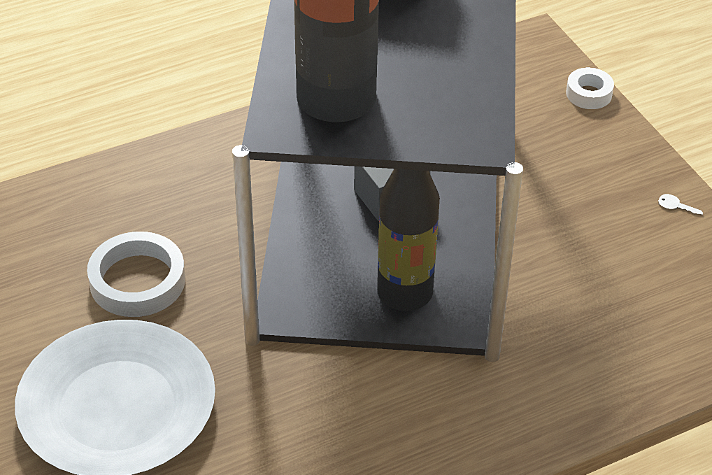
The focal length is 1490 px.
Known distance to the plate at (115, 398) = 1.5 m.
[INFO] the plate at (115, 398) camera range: 1.5 m
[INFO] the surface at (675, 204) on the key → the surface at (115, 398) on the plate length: 0.7 m
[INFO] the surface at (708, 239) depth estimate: 1.7 m
